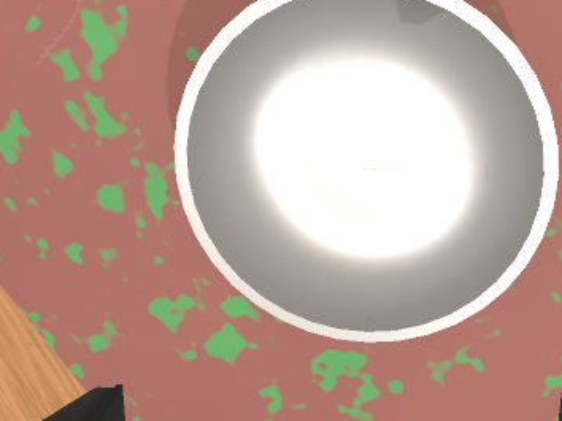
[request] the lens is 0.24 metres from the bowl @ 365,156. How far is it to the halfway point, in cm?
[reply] 12 centimeters.
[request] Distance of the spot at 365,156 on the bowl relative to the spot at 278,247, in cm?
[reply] 4.1 centimeters.
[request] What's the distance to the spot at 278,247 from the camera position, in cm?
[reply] 25.1 centimeters.
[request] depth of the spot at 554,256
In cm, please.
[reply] 24.3 centimeters.
